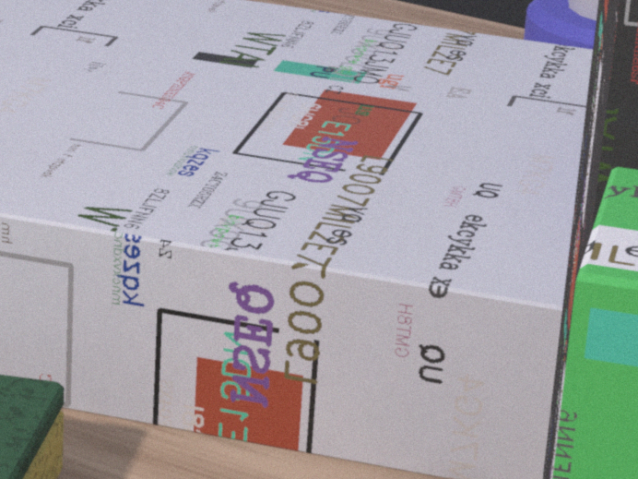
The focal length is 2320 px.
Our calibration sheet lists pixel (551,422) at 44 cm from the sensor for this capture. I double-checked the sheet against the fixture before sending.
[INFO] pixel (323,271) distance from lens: 57 cm.
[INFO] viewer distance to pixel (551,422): 44 cm.
